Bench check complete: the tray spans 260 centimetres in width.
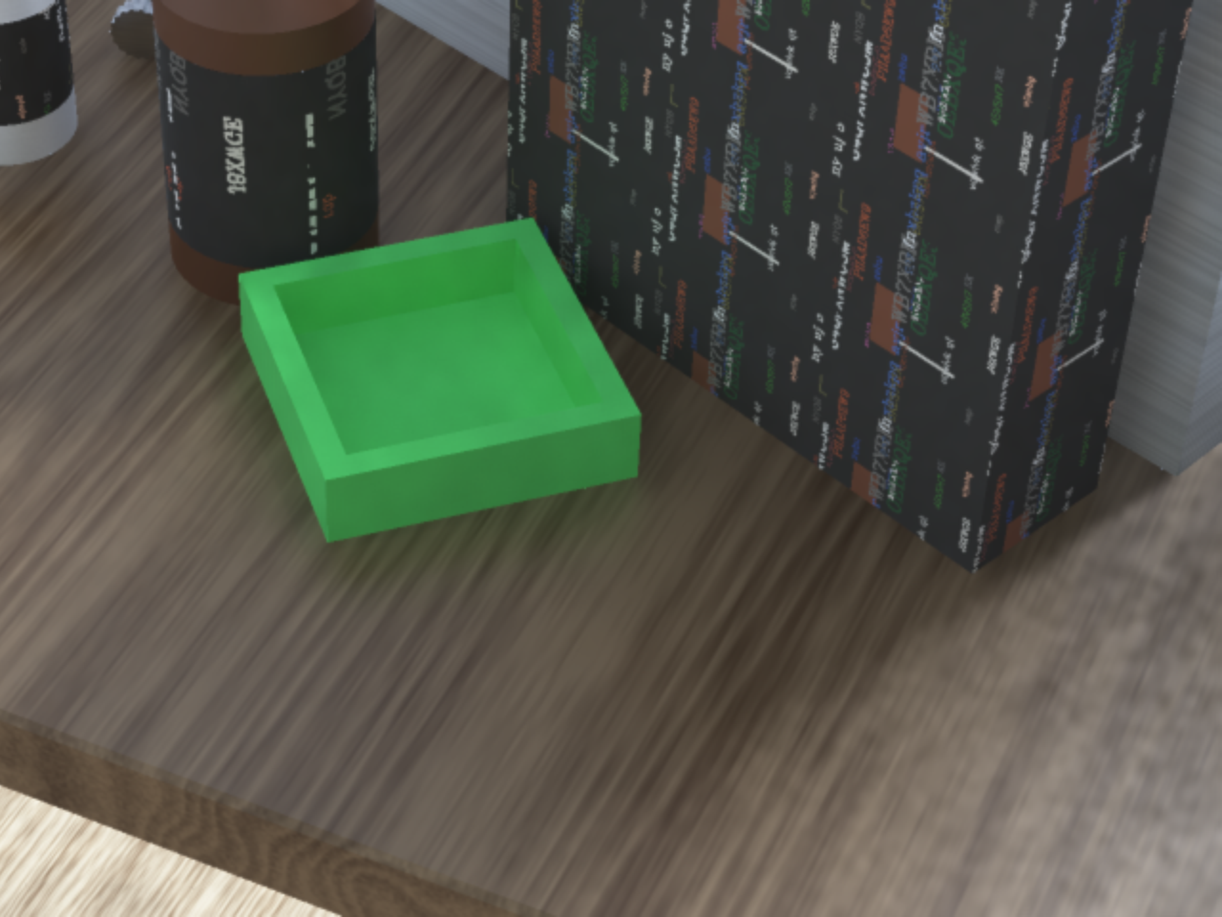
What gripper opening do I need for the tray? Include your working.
260 centimetres can't be right, so I'll go by the picture.
Depth ≈ 83.0 cm
Endpoints: (274, 410), (601, 340)
Apparent size = √((601 − 274)² + (410 − 340)²) = 334 px
Focal length ≈ 3010 px
Physical size = depth × apparent size / focal length = 83.0 × 334 / 3010 = 9.2 cm
